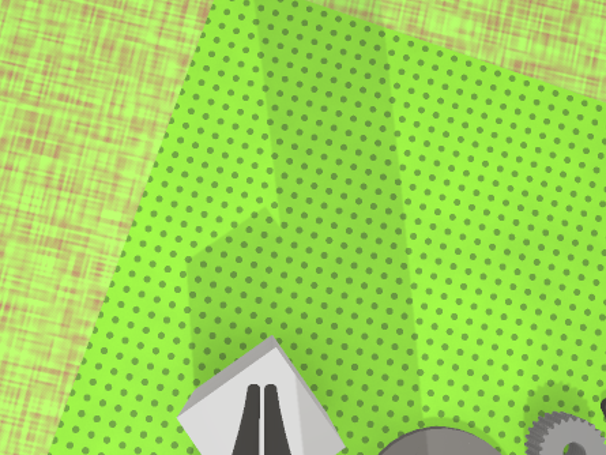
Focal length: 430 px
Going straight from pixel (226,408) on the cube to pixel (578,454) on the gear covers 0.199 m.
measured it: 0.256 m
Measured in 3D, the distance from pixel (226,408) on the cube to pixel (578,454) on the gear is 0.256 m.
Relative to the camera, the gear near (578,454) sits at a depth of 0.31 m.
